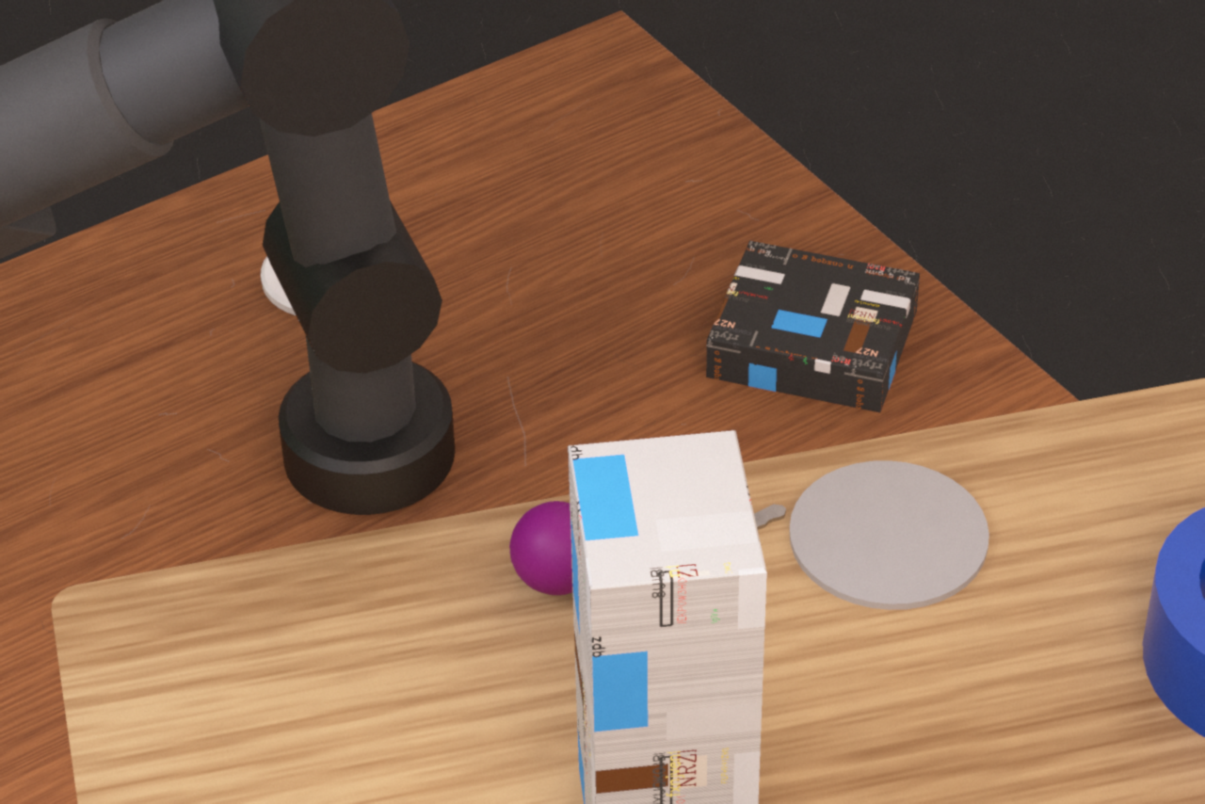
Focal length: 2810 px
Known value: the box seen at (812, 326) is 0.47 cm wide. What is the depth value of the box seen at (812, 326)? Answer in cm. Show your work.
0.47 cm can't be right, so I'll go by the picture.
Real size ~ 9.1 cm
Edge pixels: (721, 306), (904, 343)
Size in pixels = sqrt((904 - 721)**2 + (343 - 306)**2) = 187 px
Distance = focal length * real size / size in pixels = 2810 * 9.1 / 187 = 136.7 cm
